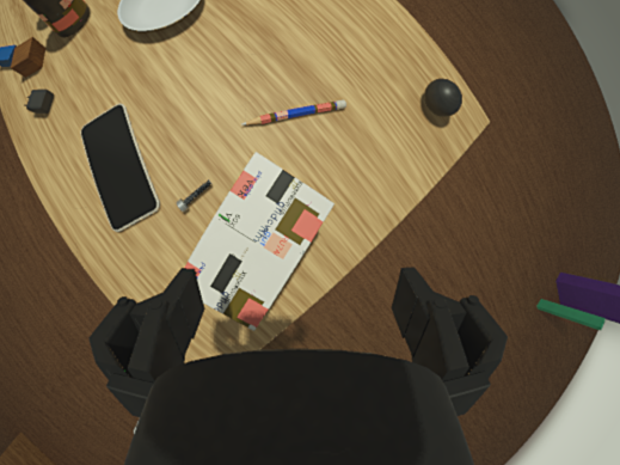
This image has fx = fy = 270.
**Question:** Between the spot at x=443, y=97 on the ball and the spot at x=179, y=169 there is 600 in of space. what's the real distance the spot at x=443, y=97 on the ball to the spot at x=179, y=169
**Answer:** It looks closer to 14 in, so I'd double-check that 600 in.

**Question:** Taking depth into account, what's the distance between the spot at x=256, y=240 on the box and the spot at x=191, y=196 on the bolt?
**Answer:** 5 in

